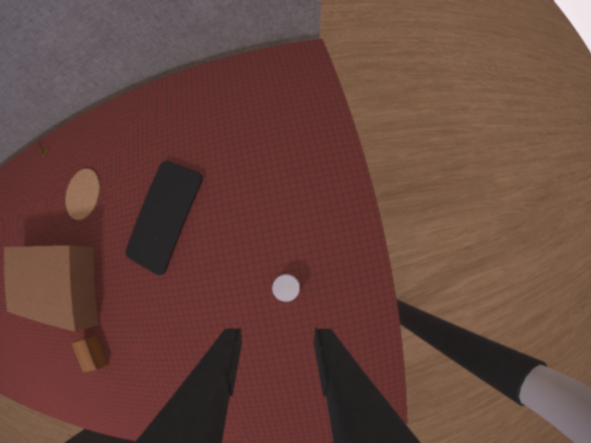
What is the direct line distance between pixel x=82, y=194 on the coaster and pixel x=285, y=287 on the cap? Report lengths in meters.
0.383 m
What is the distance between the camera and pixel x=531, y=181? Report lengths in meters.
1.176 m
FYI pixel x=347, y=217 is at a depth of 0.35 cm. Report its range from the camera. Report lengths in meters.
That 0.35 cm doesn't fit this picture. I'd estimate 0.35 m.
